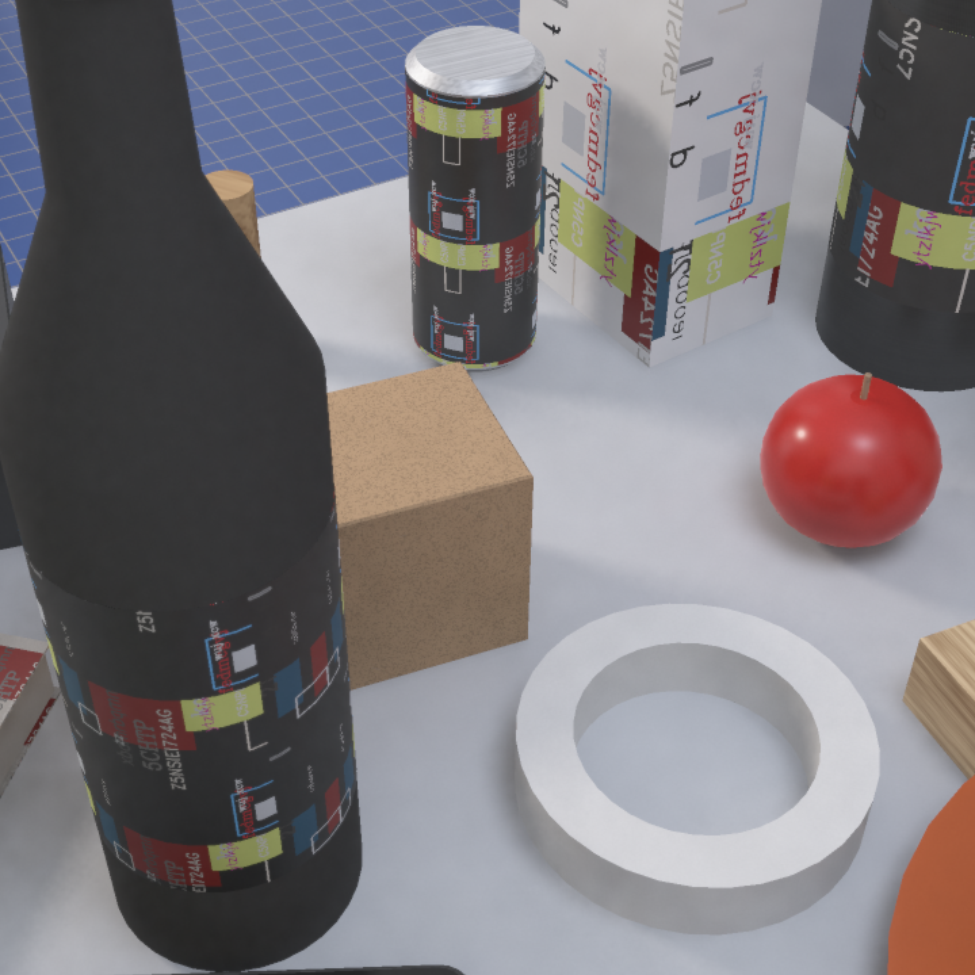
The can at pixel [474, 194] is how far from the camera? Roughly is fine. 24 in
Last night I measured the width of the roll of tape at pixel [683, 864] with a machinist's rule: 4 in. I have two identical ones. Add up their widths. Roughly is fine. 8 in
